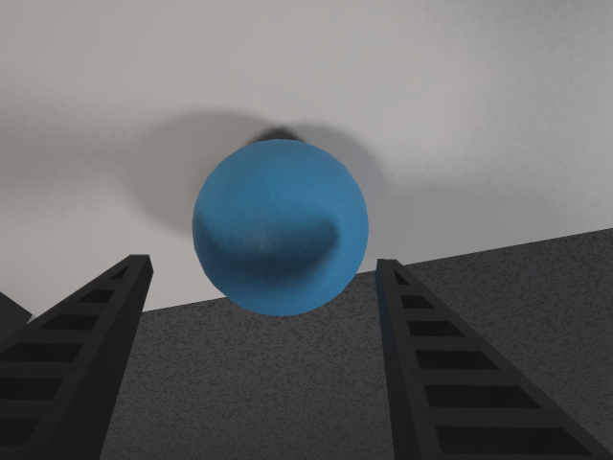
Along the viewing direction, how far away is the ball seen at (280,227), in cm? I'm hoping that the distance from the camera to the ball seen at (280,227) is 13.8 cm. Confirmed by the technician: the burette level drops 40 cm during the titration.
The ball seen at (280,227) sits about 12.2 cm away.
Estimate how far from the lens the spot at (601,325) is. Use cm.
22.1 cm, roughly.
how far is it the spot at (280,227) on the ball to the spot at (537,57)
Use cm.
9.7 cm or so.
